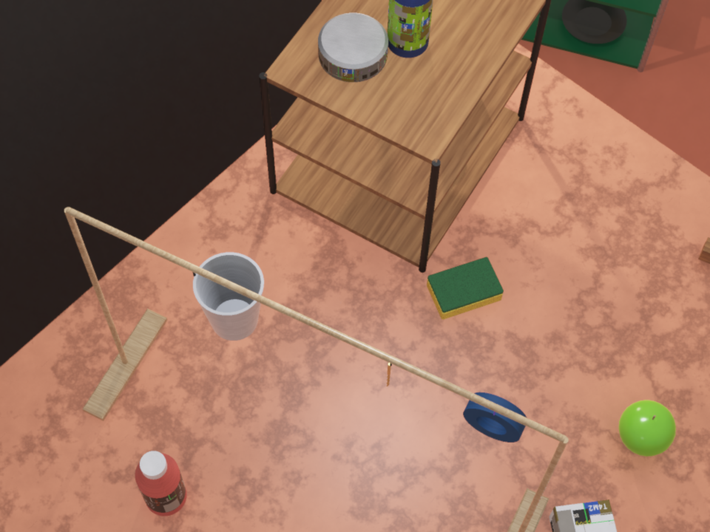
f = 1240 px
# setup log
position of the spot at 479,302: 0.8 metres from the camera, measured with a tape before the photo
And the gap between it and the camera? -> 0.8 metres
